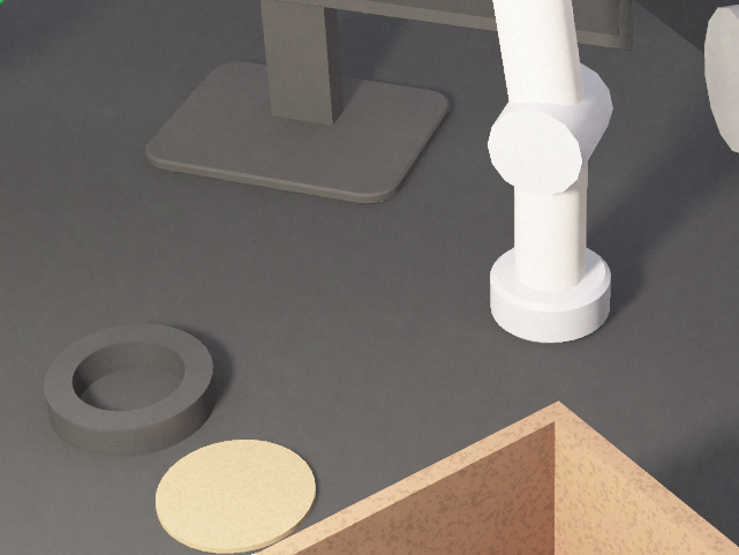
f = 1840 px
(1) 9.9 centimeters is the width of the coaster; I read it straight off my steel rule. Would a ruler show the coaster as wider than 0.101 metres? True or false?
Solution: False
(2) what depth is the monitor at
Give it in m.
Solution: 1.477
